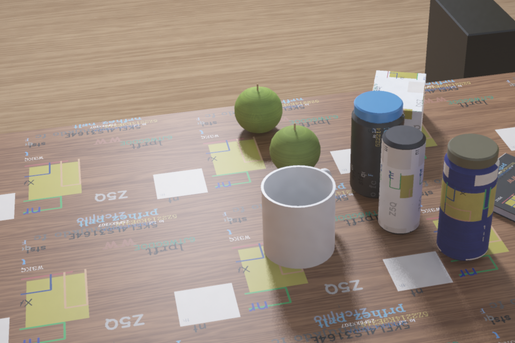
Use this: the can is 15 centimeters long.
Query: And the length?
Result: 15 centimeters
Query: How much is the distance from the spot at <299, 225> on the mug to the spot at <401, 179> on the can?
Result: 15.1 centimeters
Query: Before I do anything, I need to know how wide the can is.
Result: 5.6 centimeters
